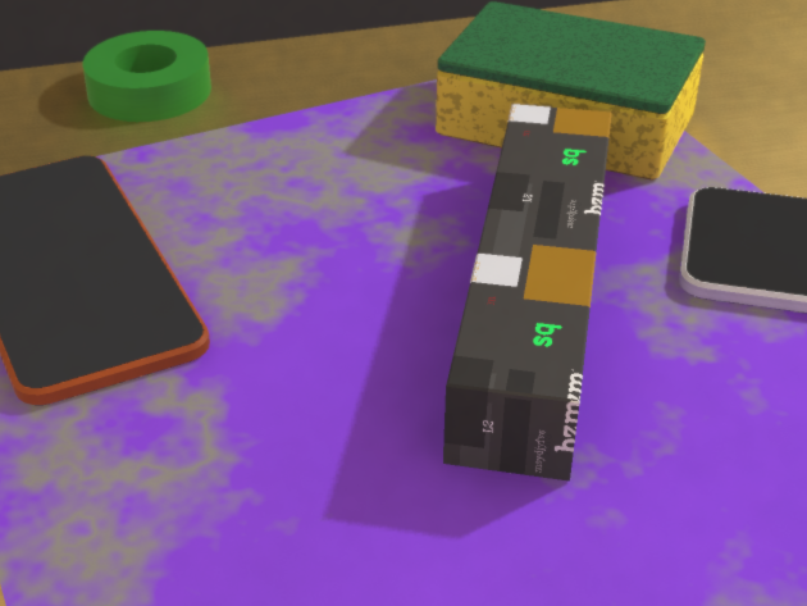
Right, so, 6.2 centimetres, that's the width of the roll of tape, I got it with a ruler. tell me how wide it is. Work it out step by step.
True size = 6.2 cm (from the question)
So the width is 6.2 cm.
